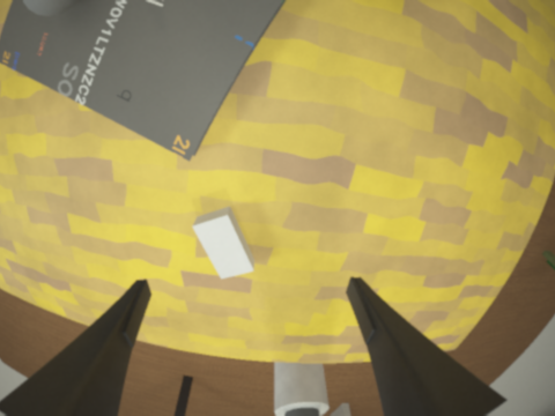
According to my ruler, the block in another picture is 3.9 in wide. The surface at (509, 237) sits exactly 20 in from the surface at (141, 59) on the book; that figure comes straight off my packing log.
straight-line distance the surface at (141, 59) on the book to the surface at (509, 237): 20 in.
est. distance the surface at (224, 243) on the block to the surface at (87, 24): 9.7 in.
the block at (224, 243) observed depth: 9.7 in.
